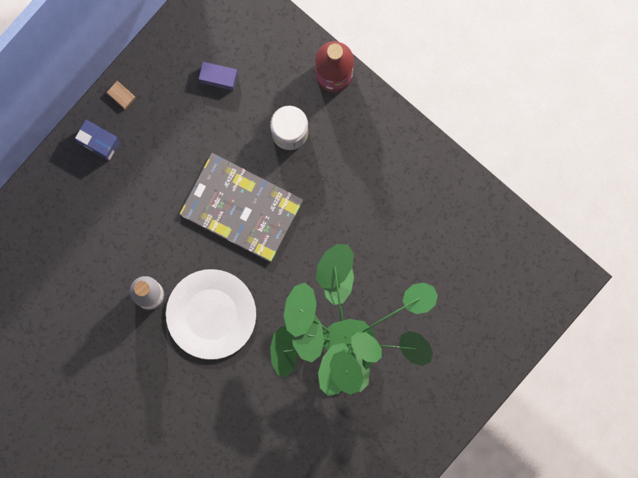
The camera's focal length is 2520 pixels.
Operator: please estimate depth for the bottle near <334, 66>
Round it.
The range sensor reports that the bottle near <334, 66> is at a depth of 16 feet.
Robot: 16 feet
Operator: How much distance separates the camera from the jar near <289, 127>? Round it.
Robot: 16 feet
